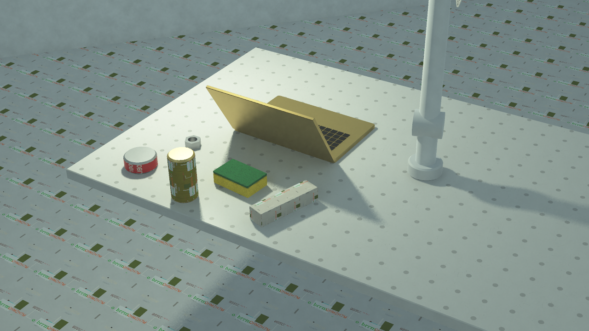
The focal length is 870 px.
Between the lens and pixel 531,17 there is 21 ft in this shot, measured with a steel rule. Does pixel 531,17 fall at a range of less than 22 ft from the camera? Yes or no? yes
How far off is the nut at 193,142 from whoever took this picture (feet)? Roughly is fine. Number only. 9
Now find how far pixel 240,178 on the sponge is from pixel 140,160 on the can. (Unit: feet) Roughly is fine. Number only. 1
